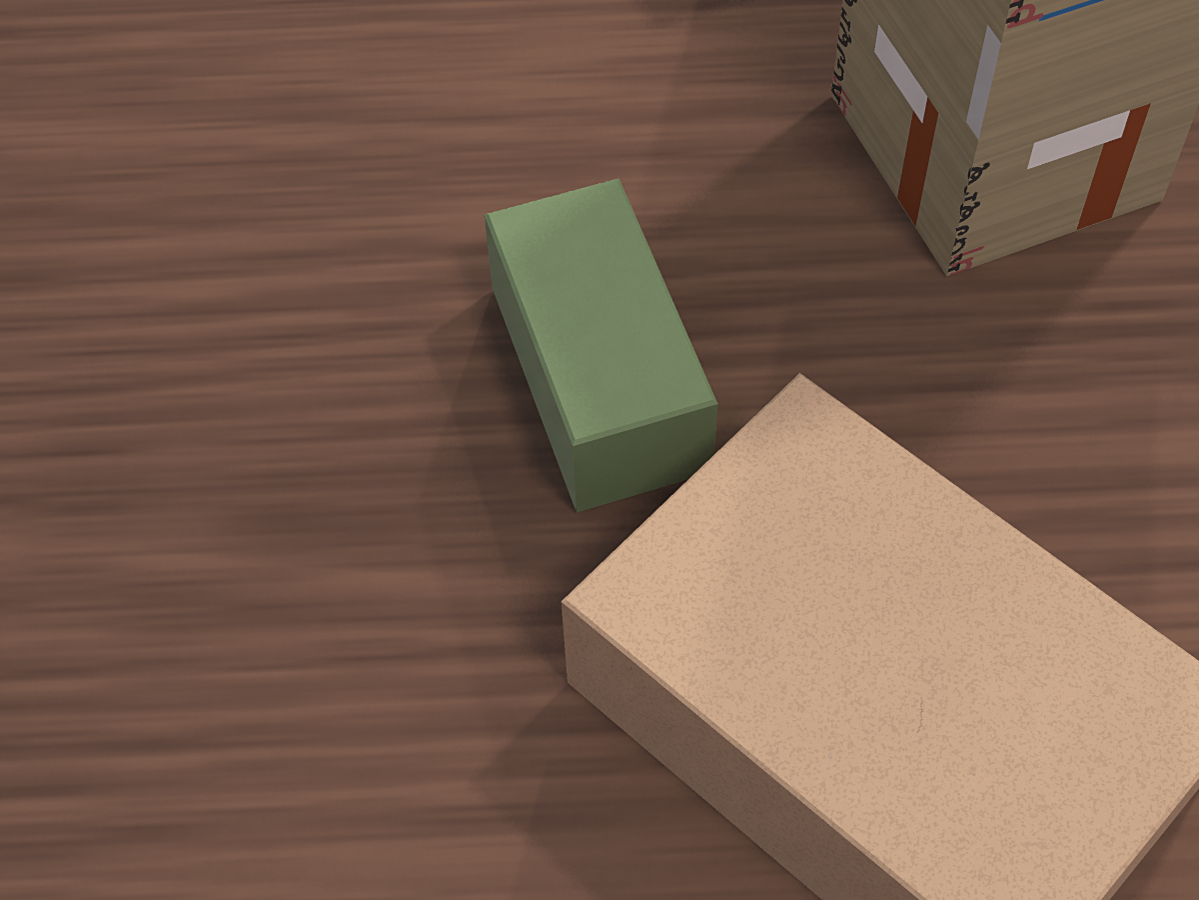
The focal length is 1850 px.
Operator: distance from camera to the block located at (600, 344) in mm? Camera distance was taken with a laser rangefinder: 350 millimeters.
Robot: 350 millimeters
